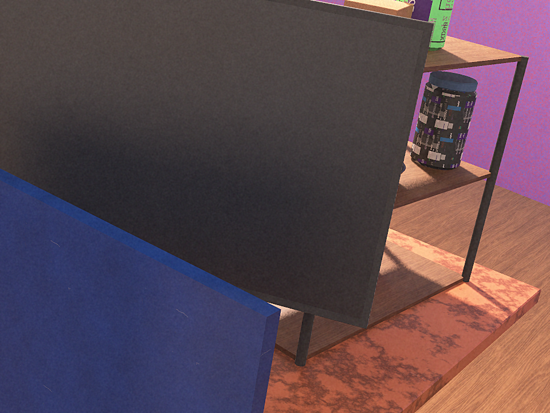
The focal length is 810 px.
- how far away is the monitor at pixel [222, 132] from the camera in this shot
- 966 millimeters
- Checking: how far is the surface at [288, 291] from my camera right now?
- 1011 millimeters
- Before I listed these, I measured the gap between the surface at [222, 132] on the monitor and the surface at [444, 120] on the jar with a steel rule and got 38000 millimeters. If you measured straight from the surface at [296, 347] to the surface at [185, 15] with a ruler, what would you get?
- 494 millimeters
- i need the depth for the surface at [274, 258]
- 1002 millimeters
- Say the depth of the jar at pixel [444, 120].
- 1322 millimeters
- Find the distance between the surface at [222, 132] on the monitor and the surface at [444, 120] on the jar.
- That 38000 millimeters doesn't fit this picture. I'd estimate 495 millimeters.
